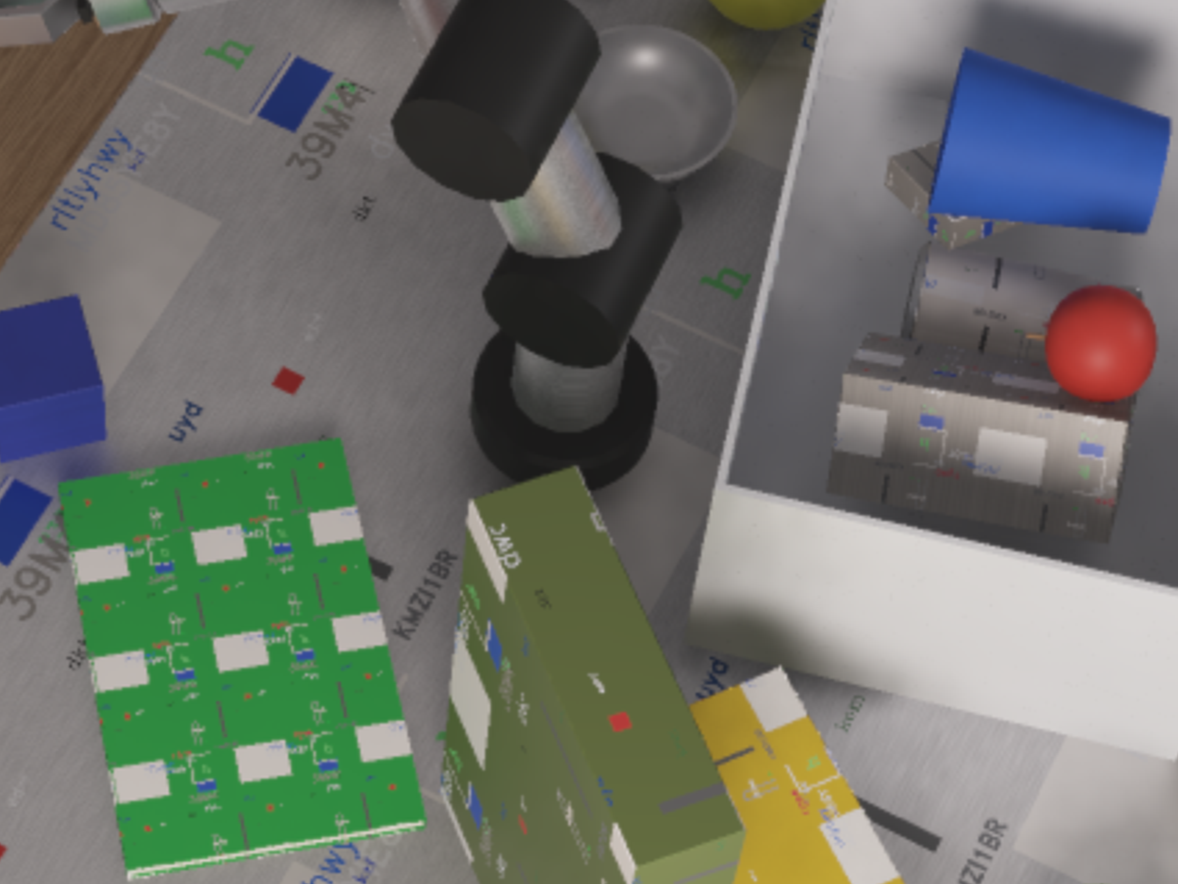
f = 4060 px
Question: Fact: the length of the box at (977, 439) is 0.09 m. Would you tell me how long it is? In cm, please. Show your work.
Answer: Real size = 9.0 cm (your figure)
No estimate is needed, so the answer is 9.0 cm.
